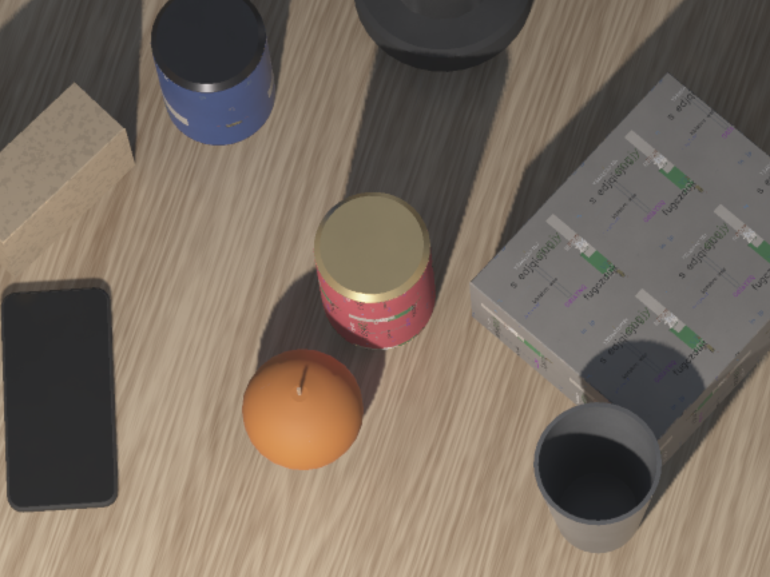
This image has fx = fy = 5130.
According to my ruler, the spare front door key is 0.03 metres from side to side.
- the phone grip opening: 0.07 metres
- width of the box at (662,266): 0.2 metres
